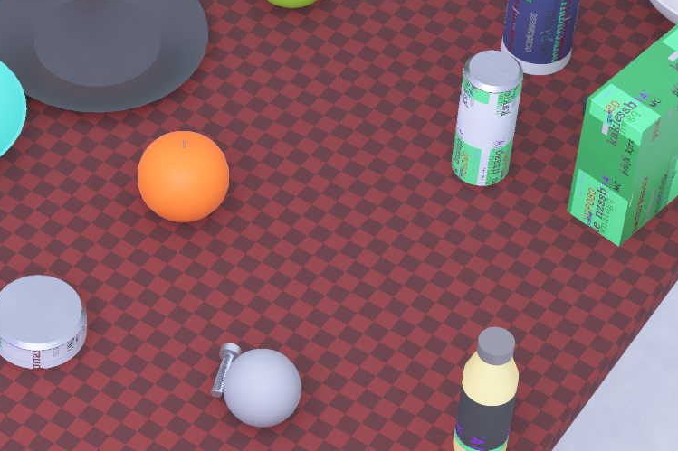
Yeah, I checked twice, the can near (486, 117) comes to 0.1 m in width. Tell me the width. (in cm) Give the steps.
True span ≈ 10.0 cm, as given
No estimate is needed, so the answer is 10.0 cm.
